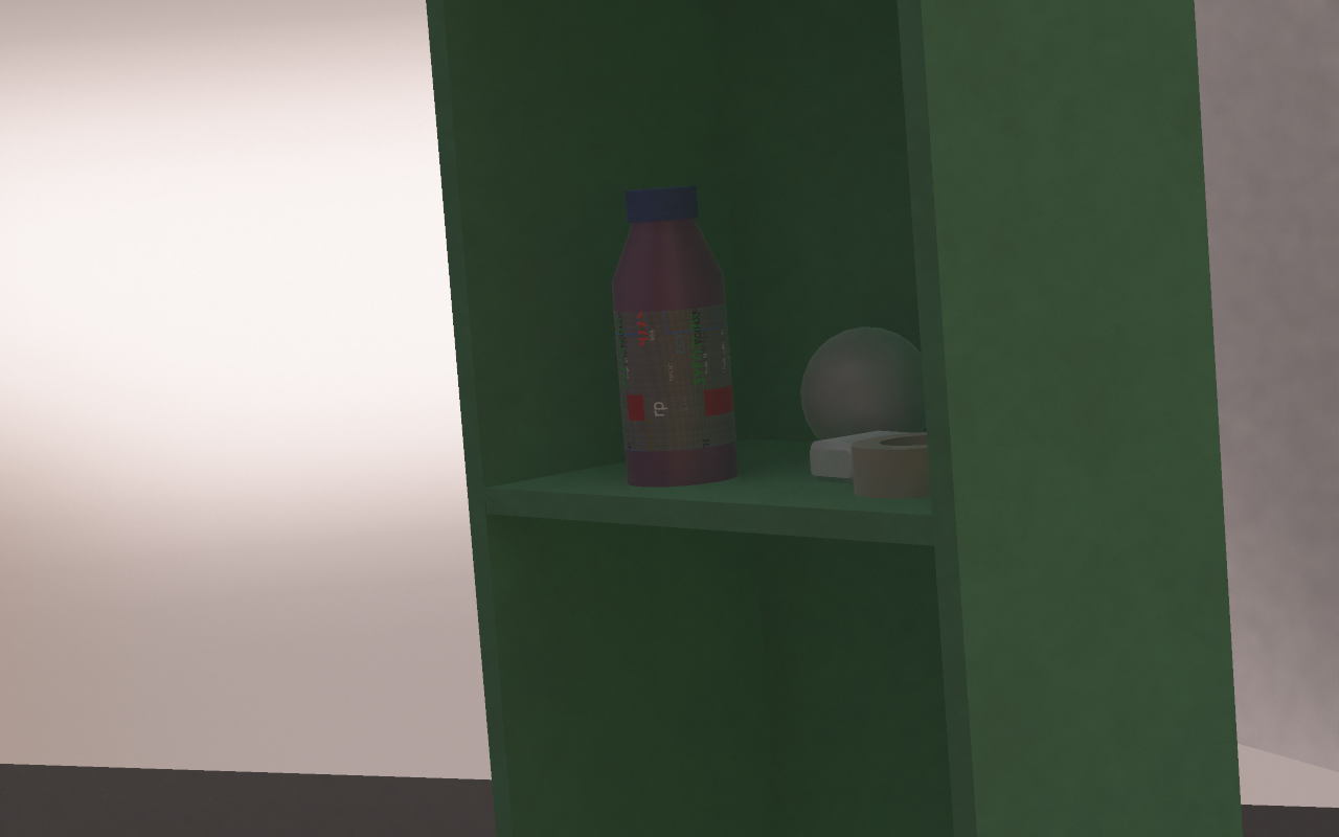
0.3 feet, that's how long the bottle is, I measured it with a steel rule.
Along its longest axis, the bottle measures 0.3 feet.
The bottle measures 0.1 feet across.
